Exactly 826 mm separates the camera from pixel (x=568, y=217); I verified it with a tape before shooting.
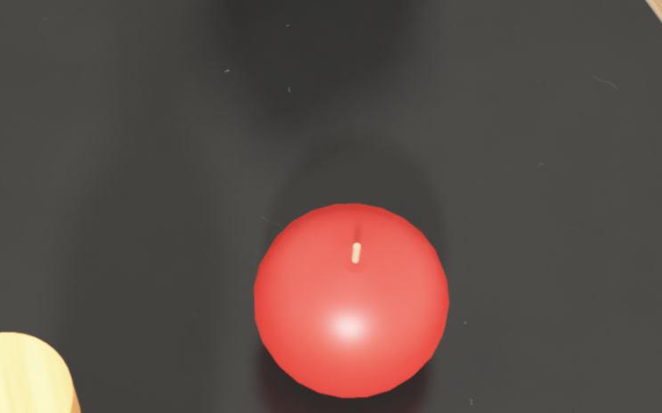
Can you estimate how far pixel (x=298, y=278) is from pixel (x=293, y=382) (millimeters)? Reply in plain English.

In the real scene, pixel (x=293, y=382) and pixel (x=298, y=278) are separated by 84 mm, point to point.

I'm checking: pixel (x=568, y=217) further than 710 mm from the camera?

yes

